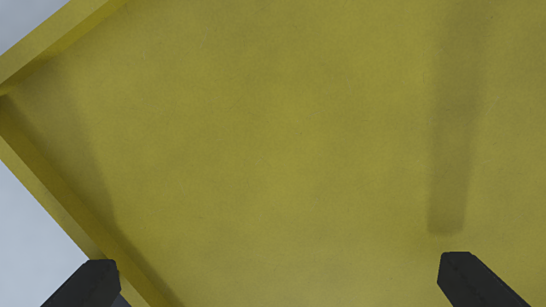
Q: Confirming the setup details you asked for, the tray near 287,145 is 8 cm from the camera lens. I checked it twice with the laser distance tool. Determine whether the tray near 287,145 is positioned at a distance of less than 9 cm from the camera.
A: Yes
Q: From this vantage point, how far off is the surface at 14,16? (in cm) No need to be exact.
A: That's 8 cm.
